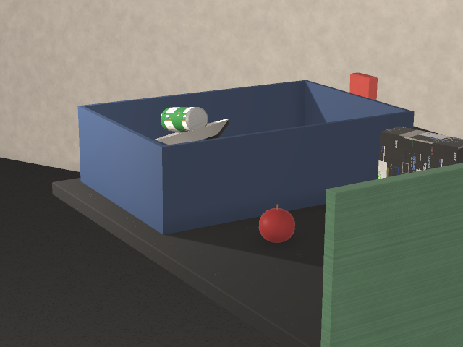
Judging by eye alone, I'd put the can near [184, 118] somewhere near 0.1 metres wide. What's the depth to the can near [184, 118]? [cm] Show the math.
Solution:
Real size ≈ 5.1 cm
Edges: (184, 107), (184, 131)
Size in pixels = 131 − 107 = 24 px
Focal length ≈ 1000 px
Distance = focal length × real size ÷ size in pixels = 1000 × 5.1 ÷ 24 = 212.5 cm
